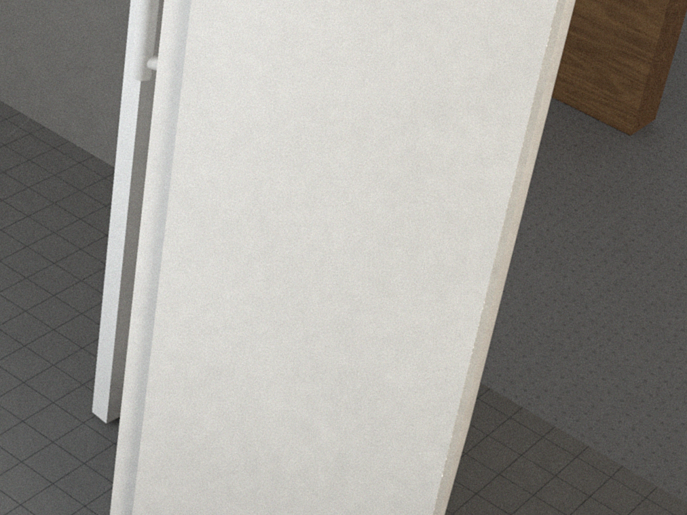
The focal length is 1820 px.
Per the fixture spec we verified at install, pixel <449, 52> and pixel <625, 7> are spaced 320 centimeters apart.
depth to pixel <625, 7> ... 418.1 centimeters
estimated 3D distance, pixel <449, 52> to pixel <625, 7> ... 320 centimeters
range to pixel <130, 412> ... 129 centimeters
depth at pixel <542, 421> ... 162.7 centimeters
